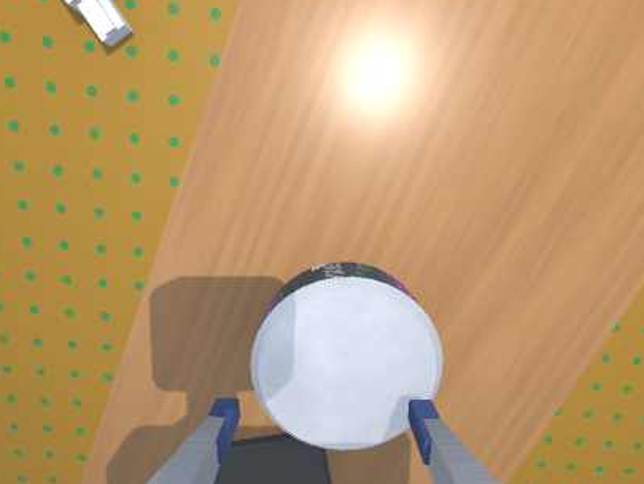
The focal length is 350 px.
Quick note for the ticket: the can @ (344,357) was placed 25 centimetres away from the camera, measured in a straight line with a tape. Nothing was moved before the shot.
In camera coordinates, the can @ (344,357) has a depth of 25 centimetres.
